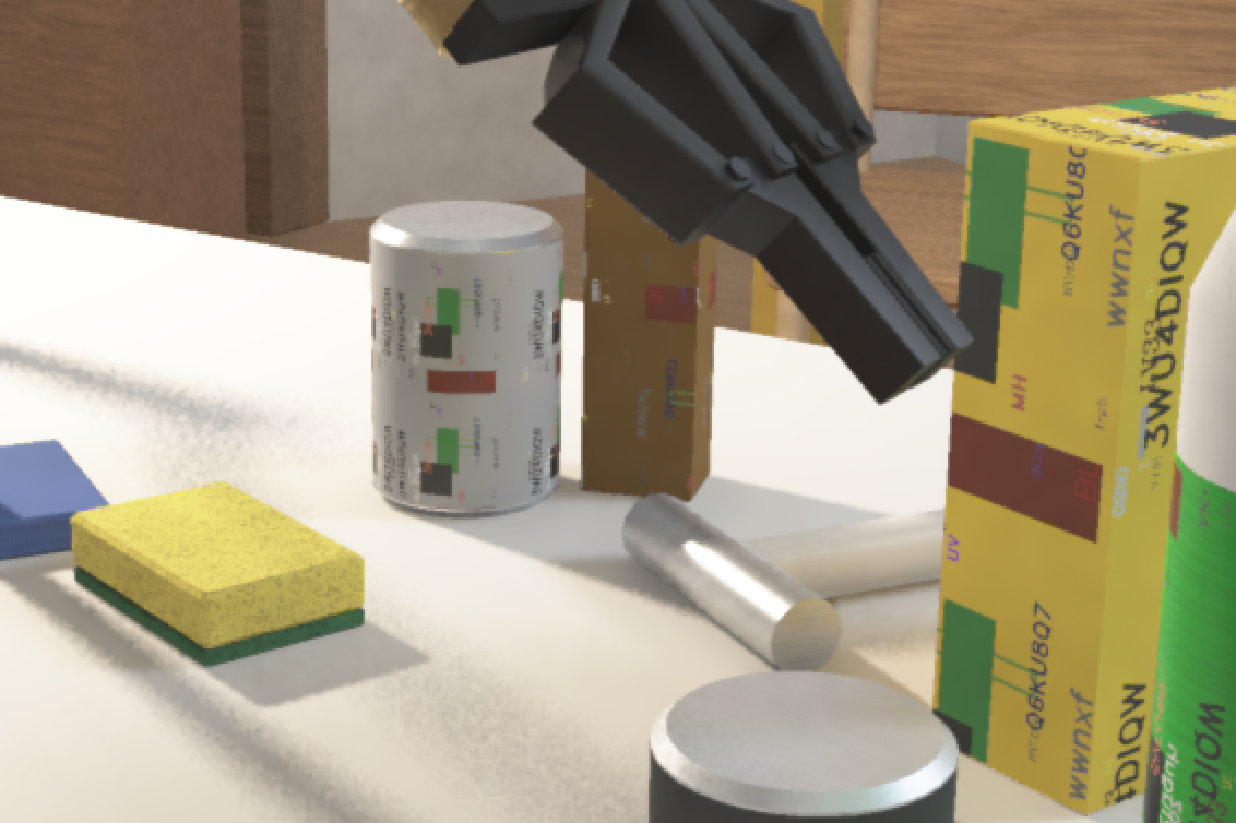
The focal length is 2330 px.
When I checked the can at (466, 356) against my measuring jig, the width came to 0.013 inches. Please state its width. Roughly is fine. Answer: Roughly 3 inches. The 0.013 inches figure must have the wrong number or unit.
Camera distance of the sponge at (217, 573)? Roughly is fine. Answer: 30 inches.
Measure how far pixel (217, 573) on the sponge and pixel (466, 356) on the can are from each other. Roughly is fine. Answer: 6 inches.
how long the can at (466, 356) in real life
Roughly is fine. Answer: 5 inches.
